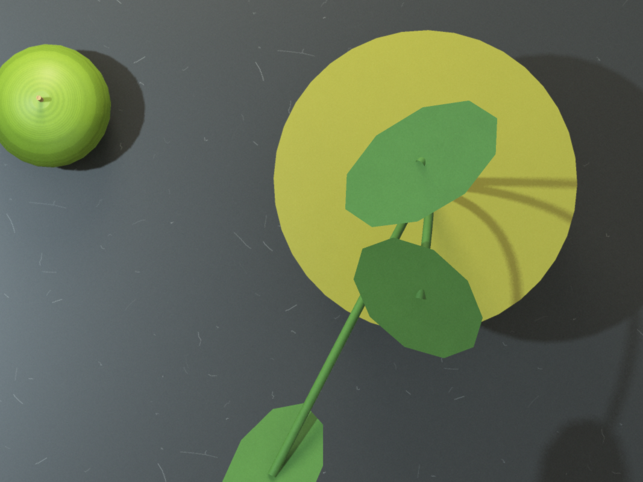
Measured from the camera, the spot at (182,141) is 1226 millimetres away.
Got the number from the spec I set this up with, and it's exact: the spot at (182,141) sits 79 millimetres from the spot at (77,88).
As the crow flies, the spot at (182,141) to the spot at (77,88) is 79 millimetres.
